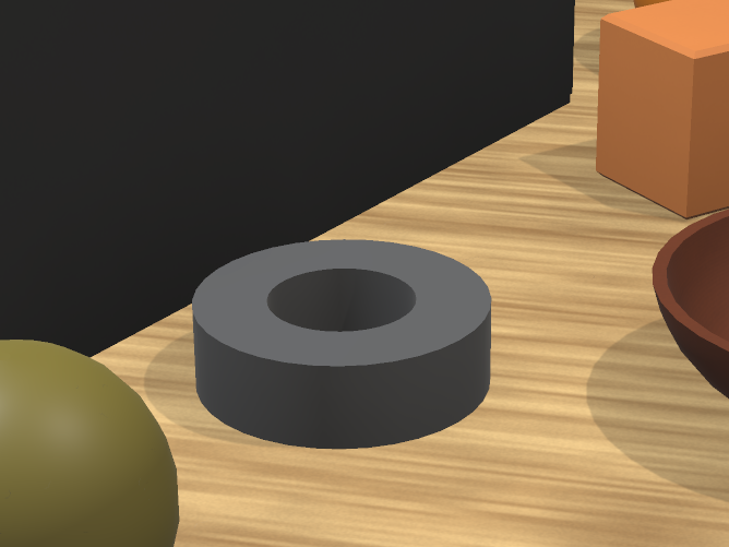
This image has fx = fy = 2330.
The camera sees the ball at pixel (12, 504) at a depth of 0.373 meters.
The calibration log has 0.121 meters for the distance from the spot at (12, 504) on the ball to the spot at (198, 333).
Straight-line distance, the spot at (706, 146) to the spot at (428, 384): 0.134 meters.
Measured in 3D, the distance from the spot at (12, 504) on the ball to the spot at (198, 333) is 0.121 meters.
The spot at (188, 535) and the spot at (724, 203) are 0.199 meters apart.
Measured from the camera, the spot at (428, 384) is 0.478 meters away.
